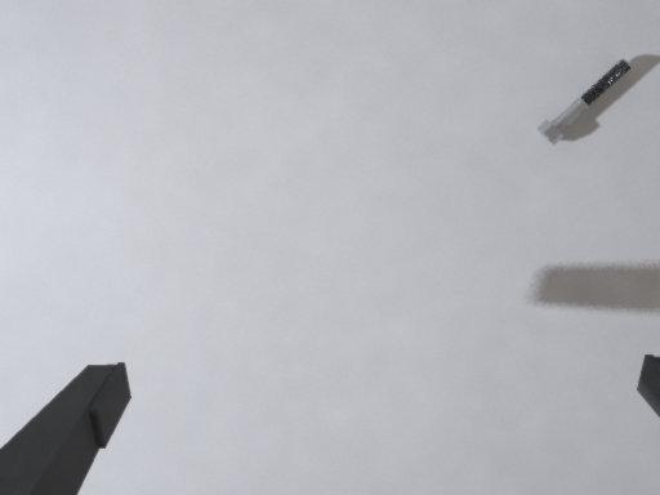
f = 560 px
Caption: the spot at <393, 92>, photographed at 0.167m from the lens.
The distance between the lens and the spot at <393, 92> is 0.167m.
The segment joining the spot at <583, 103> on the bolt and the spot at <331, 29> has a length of 0.074m.
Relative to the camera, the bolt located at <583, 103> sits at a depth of 0.153m.
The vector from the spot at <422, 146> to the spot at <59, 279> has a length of 0.14m.
